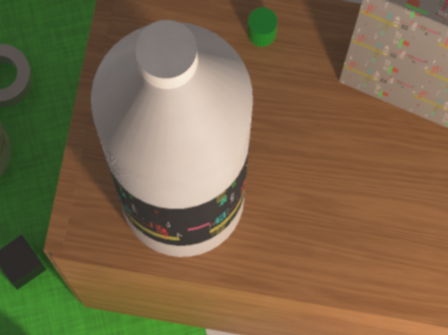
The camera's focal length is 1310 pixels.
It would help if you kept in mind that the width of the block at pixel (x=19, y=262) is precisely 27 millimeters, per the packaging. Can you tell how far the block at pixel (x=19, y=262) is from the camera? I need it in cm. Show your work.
True size ≈ 2.7 cm, as given
Endpoints: (3, 272), (34, 252)
Size in pixels = sqrt((34 - 3)^2 + (272 - 252)^2) = 37 px
Depth = focal length * true size / size in pixels = 1310 * 2.7 / 37 = 95.6 cm
